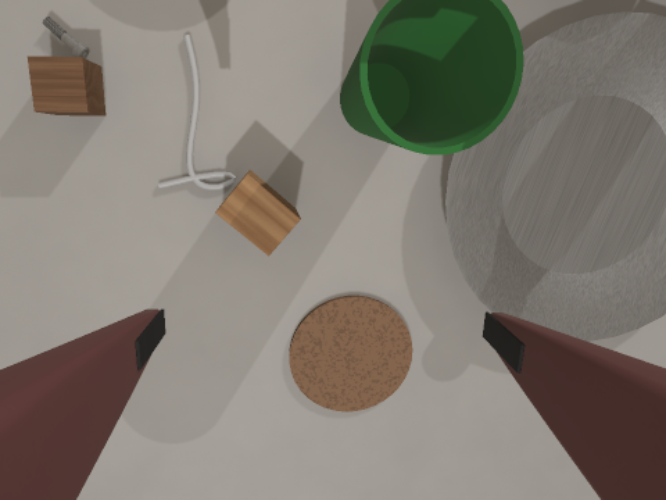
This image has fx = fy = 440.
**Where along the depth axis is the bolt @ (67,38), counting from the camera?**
235 millimeters.

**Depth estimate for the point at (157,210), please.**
271 millimeters.

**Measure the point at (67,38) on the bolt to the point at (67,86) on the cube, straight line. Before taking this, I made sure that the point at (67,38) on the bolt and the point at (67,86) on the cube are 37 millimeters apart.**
37 millimeters.

